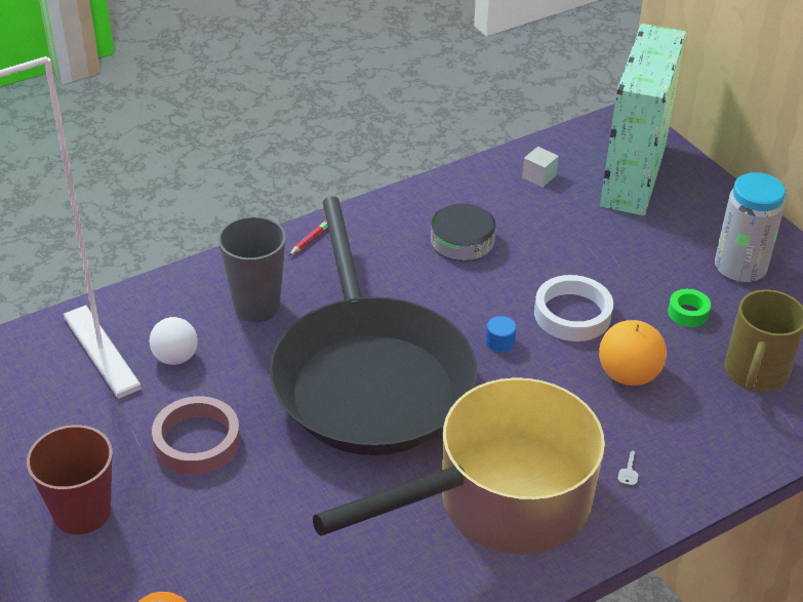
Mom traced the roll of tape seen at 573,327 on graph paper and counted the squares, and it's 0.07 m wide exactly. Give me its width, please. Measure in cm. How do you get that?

Real size = 7.0 cm, as given
Answer: 7.0 cm
